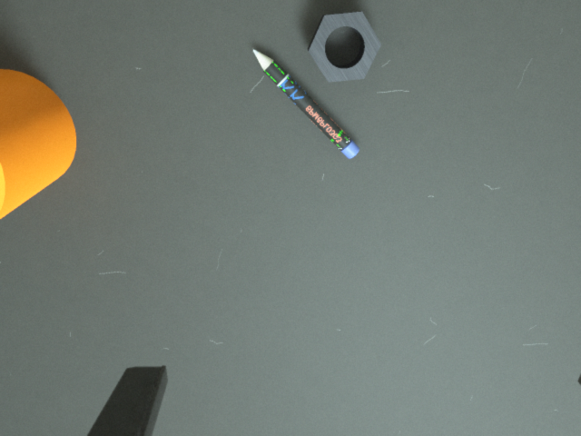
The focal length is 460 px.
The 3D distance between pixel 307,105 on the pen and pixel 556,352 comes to 30.4 centimetres.
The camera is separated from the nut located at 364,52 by 28.2 centimetres.
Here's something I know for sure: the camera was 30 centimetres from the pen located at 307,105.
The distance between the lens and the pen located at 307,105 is 30 centimetres.
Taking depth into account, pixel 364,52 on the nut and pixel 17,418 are 43.5 centimetres apart.
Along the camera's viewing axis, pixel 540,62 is 29.9 centimetres out.
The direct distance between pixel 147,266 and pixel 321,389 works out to 18.6 centimetres.
